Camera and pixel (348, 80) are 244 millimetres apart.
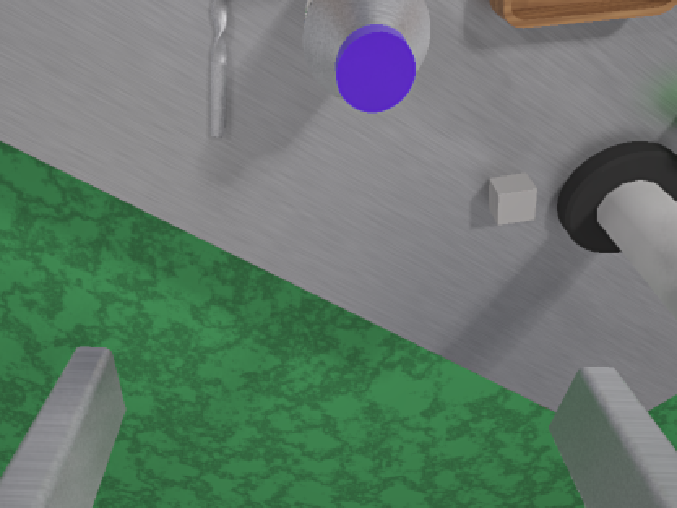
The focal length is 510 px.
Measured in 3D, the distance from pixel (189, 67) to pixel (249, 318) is 1389 millimetres.
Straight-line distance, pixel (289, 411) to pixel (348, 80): 1961 millimetres.
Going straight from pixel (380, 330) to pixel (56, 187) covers 1141 millimetres.
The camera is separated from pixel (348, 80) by 244 millimetres.
